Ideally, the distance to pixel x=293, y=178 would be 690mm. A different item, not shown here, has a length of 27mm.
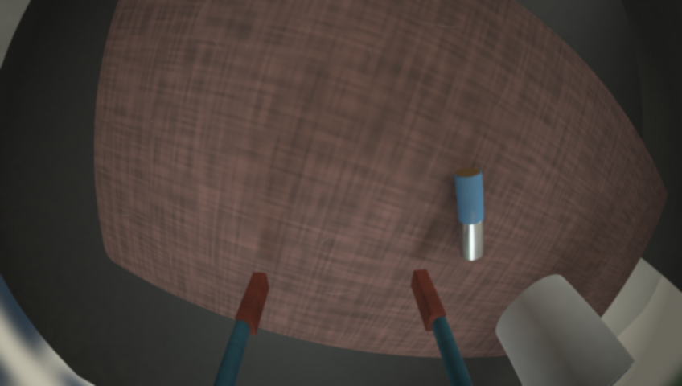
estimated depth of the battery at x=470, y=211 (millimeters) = 114
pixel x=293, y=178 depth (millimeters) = 122
